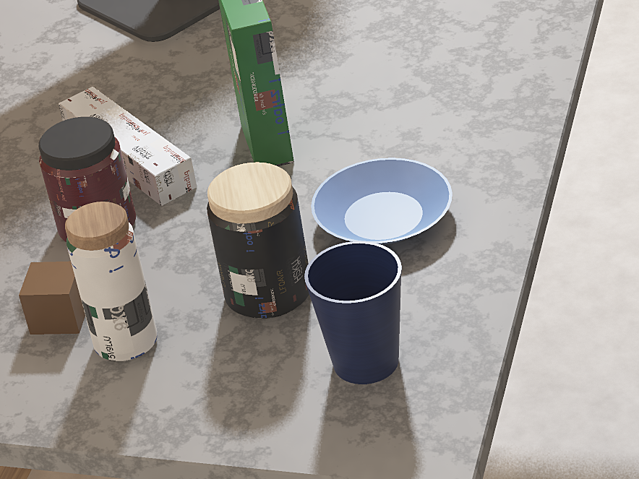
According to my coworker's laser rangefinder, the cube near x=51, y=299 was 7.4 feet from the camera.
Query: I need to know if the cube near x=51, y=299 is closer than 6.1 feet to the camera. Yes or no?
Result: No
